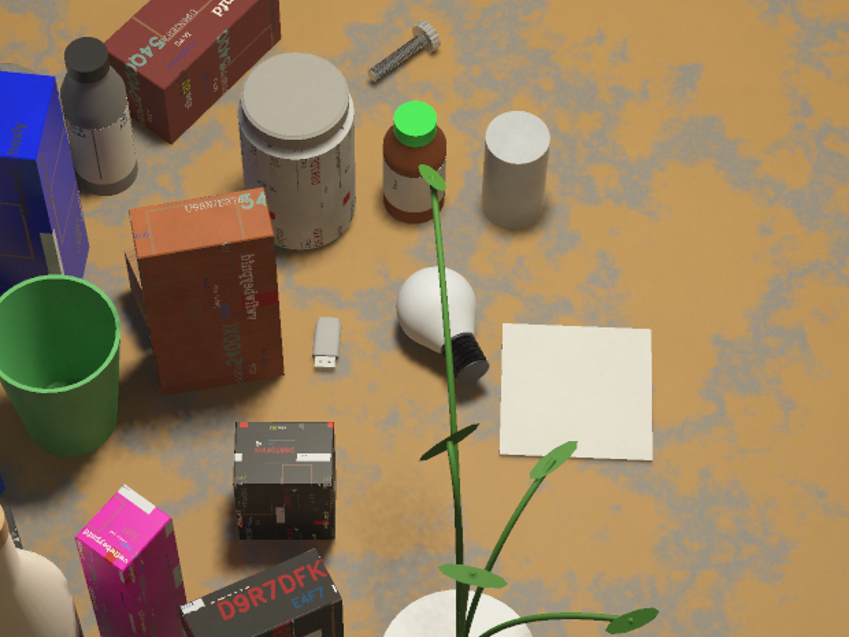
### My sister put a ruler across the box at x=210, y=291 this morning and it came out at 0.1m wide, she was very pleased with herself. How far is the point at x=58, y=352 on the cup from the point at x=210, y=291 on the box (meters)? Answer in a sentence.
It comes to 0.16m.

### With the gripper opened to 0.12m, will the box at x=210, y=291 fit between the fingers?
Yep.

